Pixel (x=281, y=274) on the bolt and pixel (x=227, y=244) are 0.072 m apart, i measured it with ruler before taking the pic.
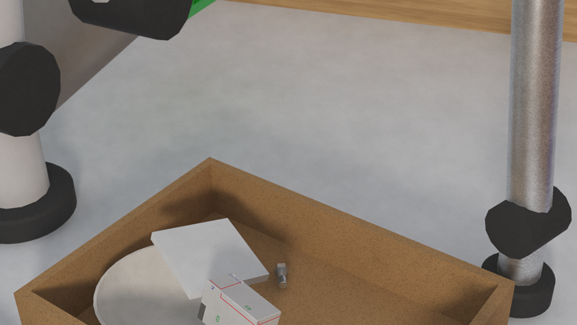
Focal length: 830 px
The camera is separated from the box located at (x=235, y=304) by 0.66 m.
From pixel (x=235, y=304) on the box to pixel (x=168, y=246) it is 0.111 m.
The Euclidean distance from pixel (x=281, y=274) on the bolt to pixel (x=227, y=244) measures 0.072 m.
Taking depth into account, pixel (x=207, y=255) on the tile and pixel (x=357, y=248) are 0.15 m apart.
